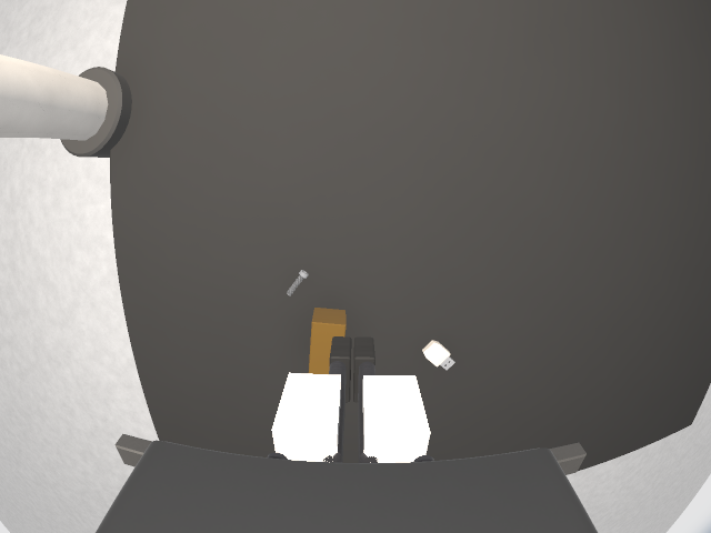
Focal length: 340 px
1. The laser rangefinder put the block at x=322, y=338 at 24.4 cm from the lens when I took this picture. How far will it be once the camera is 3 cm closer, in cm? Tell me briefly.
That would be 21.4 cm.
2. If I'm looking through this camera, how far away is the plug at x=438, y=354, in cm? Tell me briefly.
Depth: 27.8 cm.
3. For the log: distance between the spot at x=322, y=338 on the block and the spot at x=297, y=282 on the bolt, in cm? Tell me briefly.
4.7 cm
